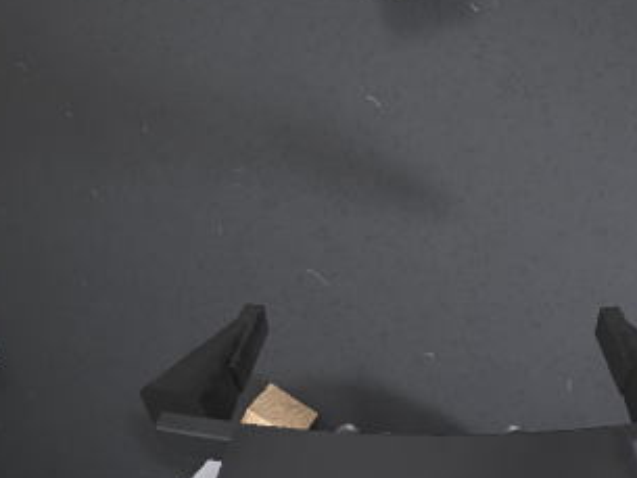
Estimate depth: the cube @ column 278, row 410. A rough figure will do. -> 23 centimeters
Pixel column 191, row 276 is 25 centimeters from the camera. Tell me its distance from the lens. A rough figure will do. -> 25 centimeters
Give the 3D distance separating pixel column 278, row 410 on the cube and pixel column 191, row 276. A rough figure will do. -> 8 centimeters
